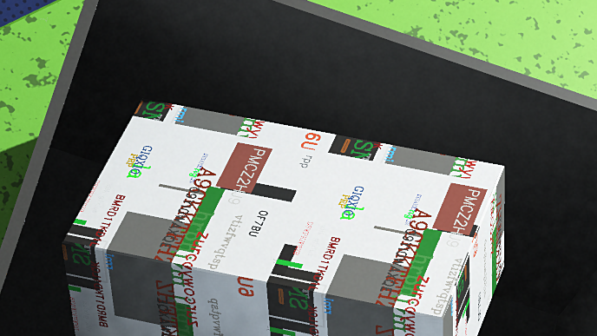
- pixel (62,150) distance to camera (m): 1.45
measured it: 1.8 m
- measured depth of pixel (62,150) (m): 1.8
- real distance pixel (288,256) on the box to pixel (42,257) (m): 0.31
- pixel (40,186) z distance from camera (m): 1.79
